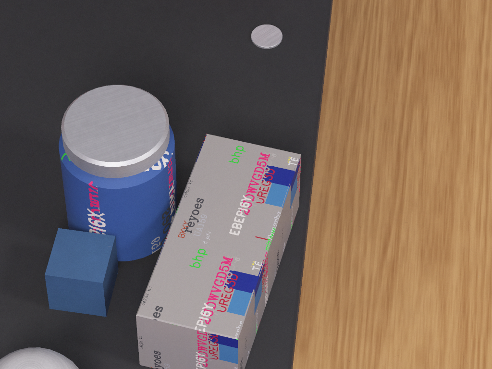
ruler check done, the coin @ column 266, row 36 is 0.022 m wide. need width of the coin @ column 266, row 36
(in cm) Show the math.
Actual size ~ 2.2 cm (given)
Answer: 2.2 cm
